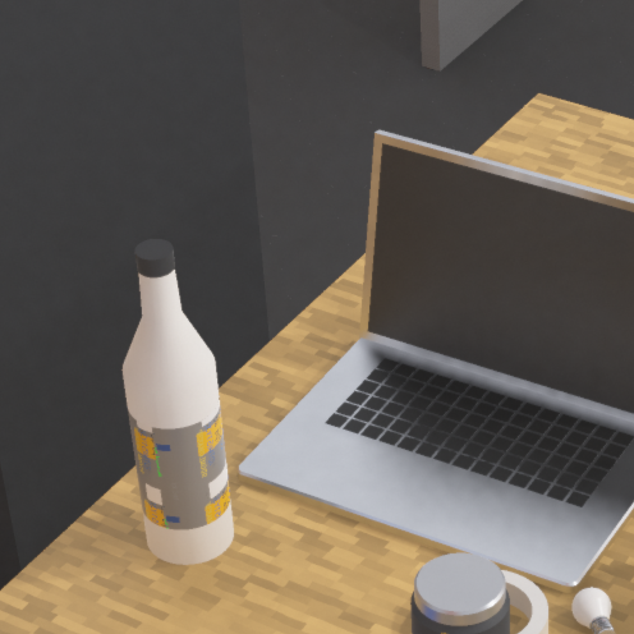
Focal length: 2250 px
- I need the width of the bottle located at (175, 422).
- About 0.07 m
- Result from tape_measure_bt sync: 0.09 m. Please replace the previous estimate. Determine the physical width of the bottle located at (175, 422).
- 0.09 m
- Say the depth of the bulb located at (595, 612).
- About 2.26 m
